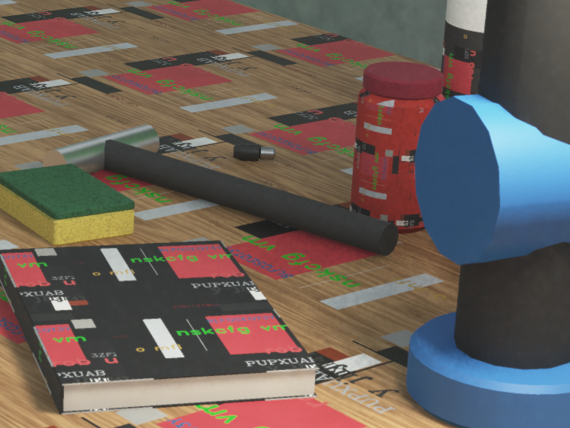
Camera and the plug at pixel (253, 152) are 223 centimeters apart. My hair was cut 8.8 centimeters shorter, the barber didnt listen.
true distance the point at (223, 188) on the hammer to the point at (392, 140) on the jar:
18.8 centimeters
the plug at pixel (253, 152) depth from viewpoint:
223 centimeters
